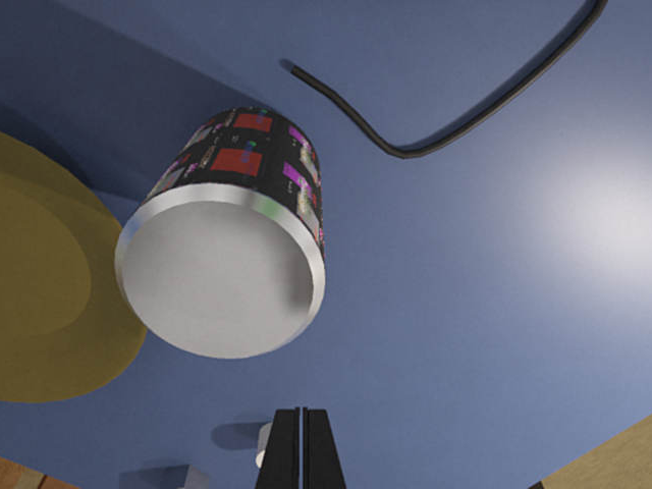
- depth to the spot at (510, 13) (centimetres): 21.9
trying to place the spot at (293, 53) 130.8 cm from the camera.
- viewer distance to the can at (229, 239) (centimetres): 14.9
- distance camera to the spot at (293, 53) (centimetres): 22.4
